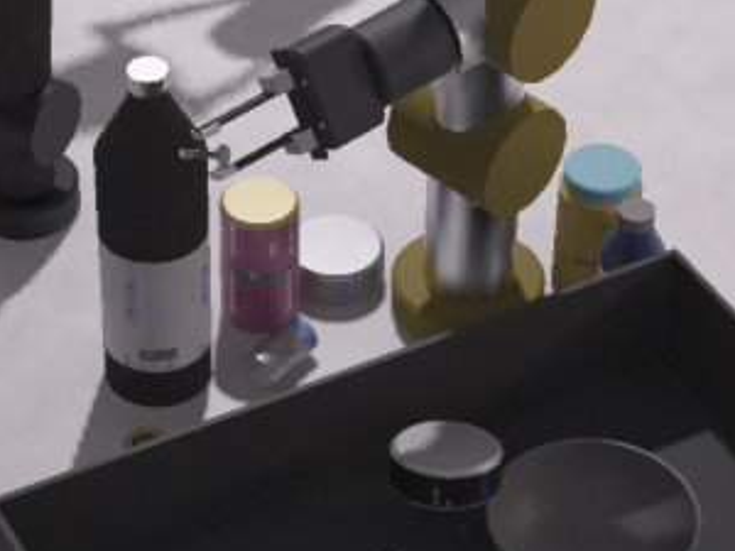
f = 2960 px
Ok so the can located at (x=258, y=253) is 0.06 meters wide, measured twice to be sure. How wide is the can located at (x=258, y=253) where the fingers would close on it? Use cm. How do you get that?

True size ≈ 6.0 cm, as given
So the width is 6.0 cm.
